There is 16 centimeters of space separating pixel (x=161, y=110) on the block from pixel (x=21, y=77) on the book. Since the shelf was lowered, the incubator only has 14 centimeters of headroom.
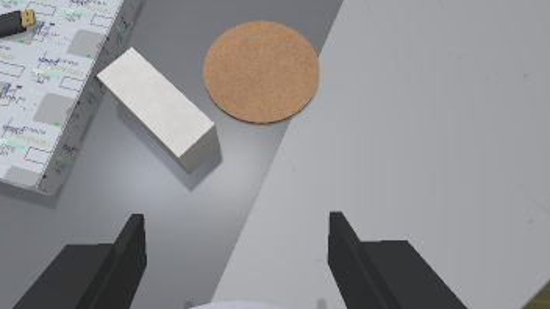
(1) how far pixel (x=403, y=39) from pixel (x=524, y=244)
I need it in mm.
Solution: Approximately 235 mm.
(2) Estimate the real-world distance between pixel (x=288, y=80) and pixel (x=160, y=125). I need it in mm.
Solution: Approximately 153 mm.
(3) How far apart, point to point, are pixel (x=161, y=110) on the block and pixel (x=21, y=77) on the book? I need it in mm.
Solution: 160 mm.
